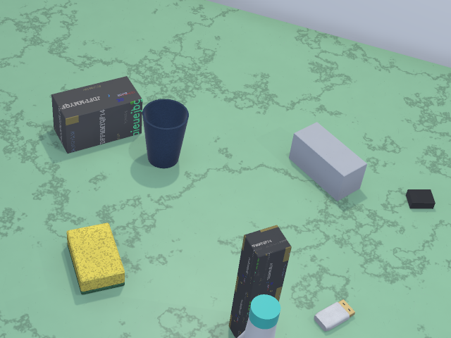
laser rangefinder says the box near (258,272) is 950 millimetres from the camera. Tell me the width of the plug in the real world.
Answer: about 28 millimetres
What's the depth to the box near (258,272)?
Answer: 950 millimetres
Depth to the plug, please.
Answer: about 1093 millimetres
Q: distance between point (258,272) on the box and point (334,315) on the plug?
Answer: about 192 millimetres
